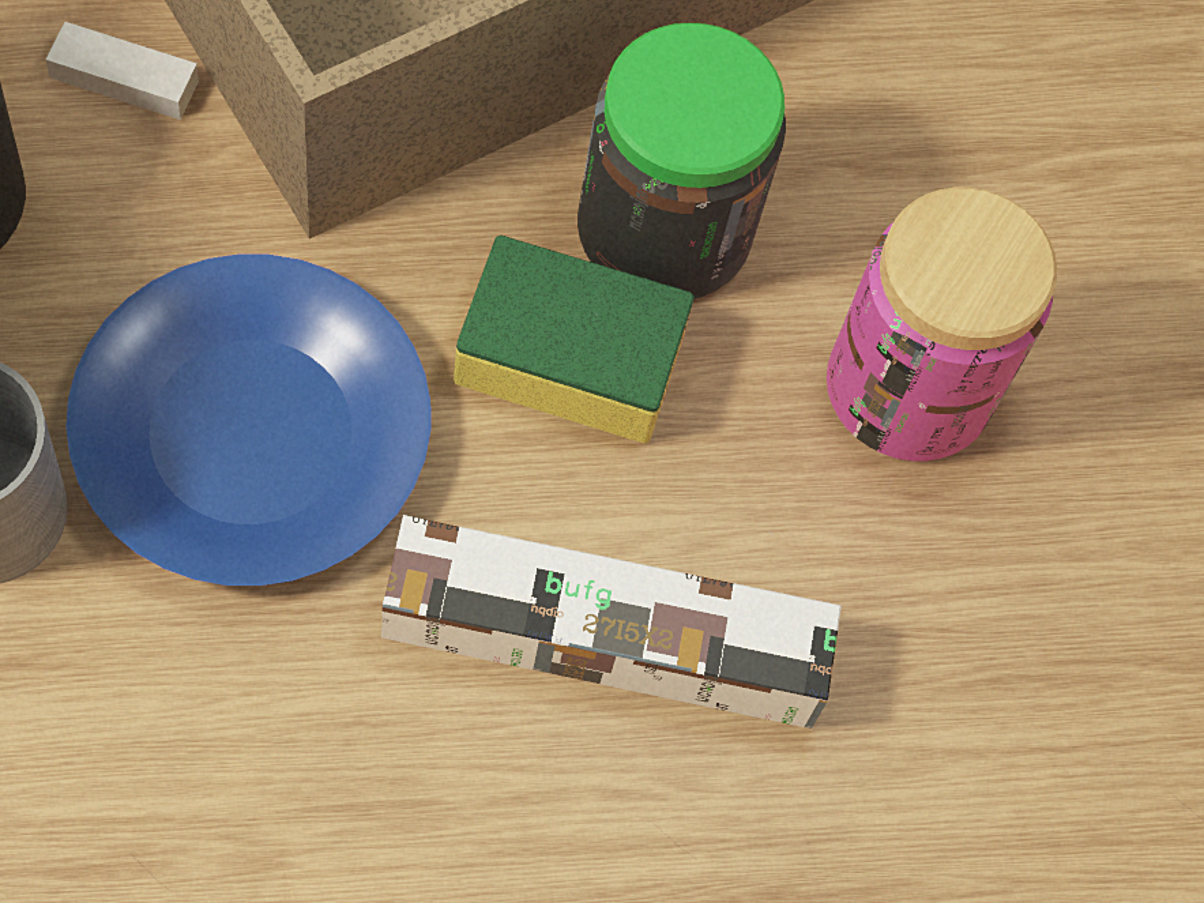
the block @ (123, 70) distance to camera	1132 millimetres
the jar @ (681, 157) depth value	992 millimetres
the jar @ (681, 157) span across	80 millimetres
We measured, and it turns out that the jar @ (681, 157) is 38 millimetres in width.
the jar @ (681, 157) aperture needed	38 millimetres
